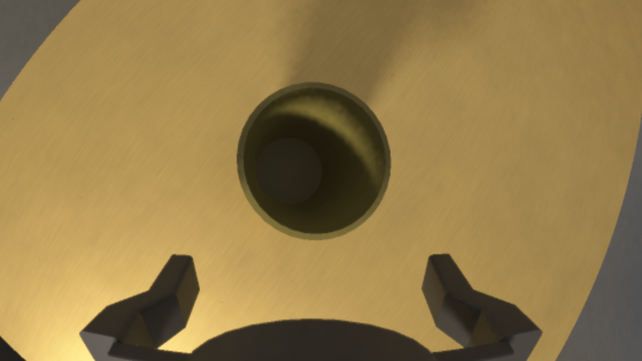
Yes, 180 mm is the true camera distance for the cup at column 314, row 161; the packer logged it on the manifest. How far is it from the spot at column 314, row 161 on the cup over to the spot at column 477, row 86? roughly 127 mm
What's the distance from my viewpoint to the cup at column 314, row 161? 180 mm
